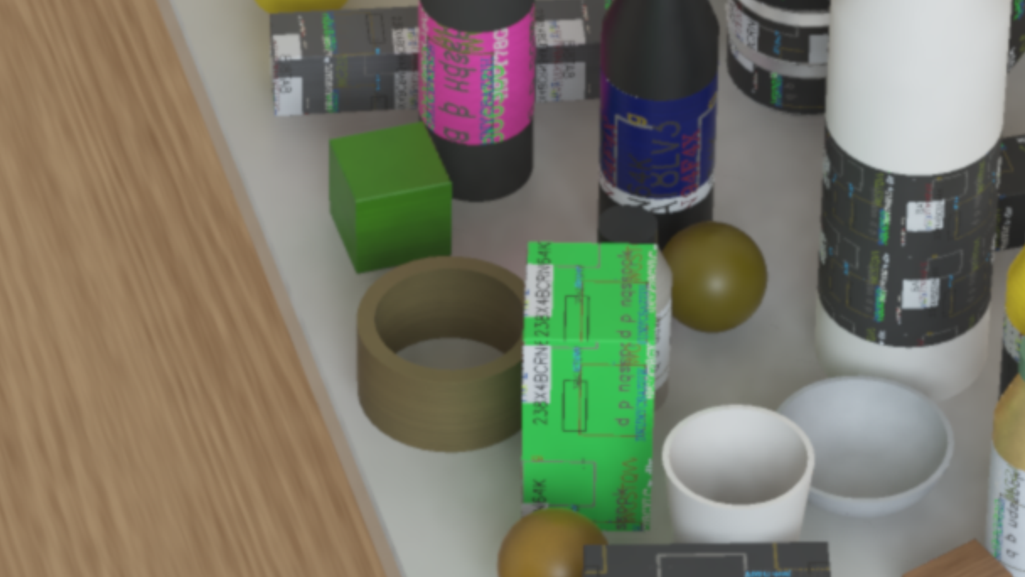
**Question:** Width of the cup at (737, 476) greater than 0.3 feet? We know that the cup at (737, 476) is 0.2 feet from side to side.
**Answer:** Nope.

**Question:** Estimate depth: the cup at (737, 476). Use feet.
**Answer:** 9.6 feet.

